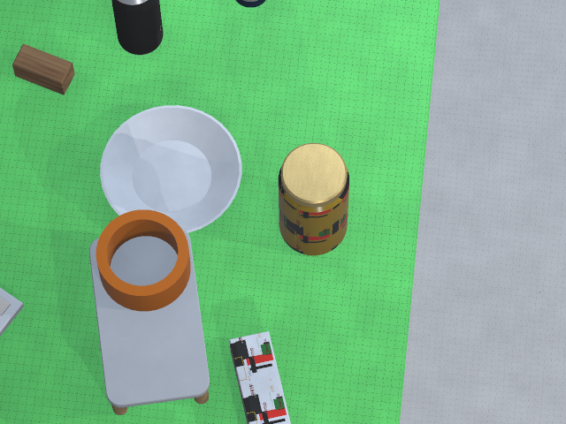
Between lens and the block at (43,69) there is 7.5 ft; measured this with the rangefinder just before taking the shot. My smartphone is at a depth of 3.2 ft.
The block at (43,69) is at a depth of 7.5 ft.
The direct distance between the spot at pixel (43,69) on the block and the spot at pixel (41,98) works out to 0.1 ft.
